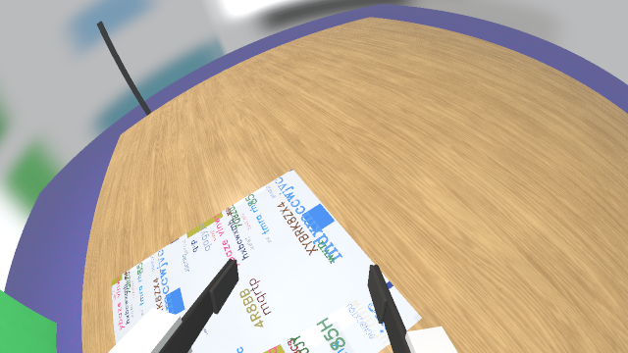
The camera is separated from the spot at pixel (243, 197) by 273 mm.
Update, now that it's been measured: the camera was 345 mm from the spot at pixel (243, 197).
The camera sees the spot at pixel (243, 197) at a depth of 345 mm.
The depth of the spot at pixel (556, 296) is 137 mm.
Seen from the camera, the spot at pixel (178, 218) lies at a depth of 348 mm.
